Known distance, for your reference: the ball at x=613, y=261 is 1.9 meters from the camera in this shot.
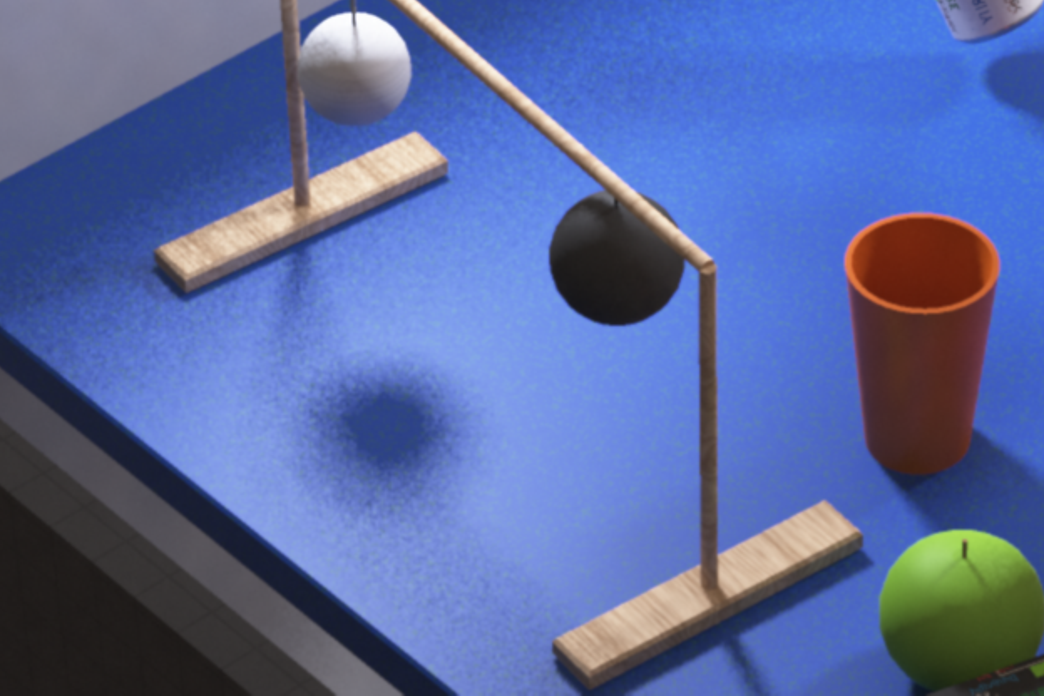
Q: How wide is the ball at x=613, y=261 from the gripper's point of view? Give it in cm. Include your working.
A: Depth = 190.0 cm (as stated)
Edges: (558, 223), (659, 311)
Size in pixels = √((659 - 558)² + (311 - 223)²) = 134 px
Focal length ≈ 5120 px
Actual size = depth · size in pixels / focal length = 190.0 · 134 / 5120 = 5.0 cm
